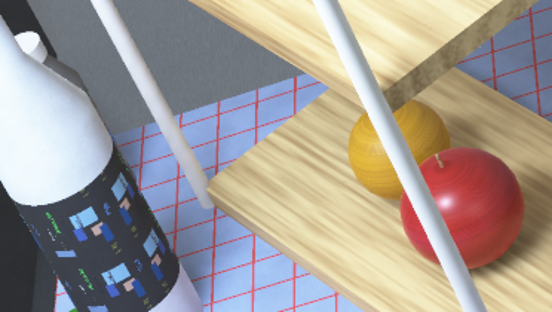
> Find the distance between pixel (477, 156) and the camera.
2.04m
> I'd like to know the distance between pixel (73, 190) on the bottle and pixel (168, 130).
0.17m
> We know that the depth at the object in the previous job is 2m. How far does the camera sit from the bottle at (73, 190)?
2.06m
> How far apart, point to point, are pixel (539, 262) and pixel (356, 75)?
0.31m
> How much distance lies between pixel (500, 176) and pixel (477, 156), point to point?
0.02m
